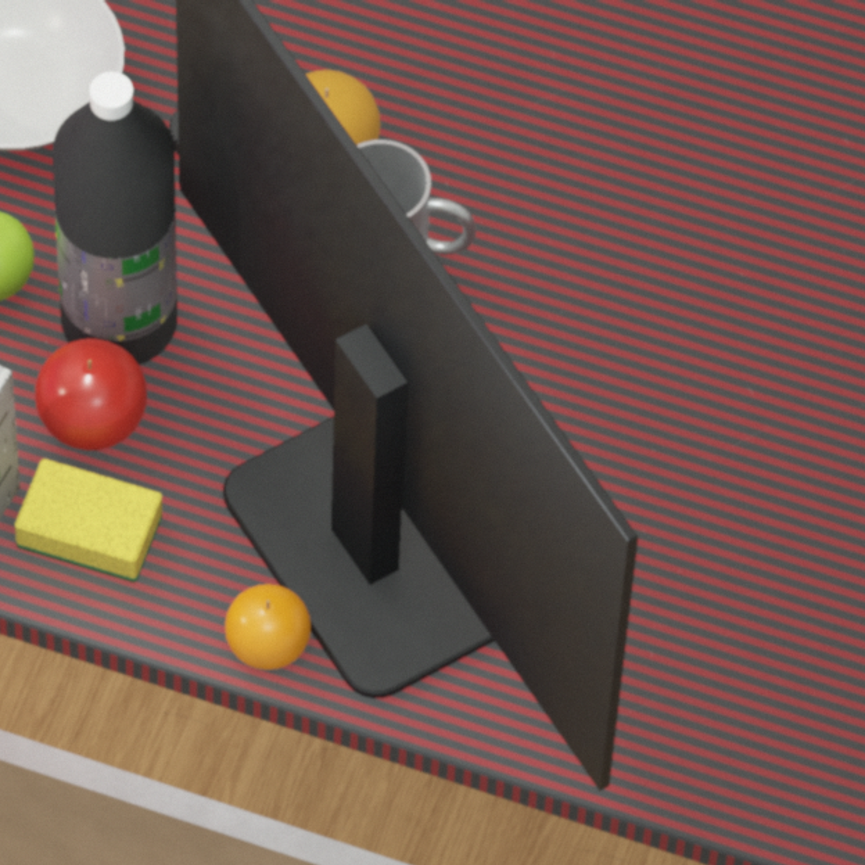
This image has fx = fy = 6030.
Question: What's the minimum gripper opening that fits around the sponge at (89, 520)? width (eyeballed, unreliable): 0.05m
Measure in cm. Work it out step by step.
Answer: Depth: about 442.5 cm
Opposite edges: (75, 565), (101, 476)
Span in pixels = sqrt((101 - 75)^2 + (565 - 476)^2) = 93 px
True span = depth * span in pixels / focal length = 442.5 * 93 / 6030 = 6.8 cm
